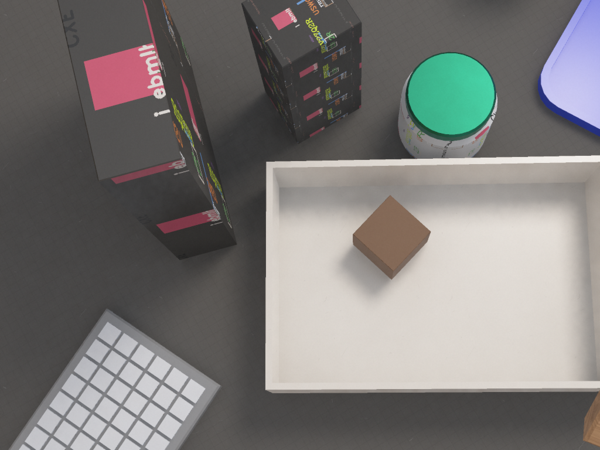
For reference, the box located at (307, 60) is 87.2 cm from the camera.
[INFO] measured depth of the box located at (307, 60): 87.2 cm
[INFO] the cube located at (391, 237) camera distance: 99.5 cm
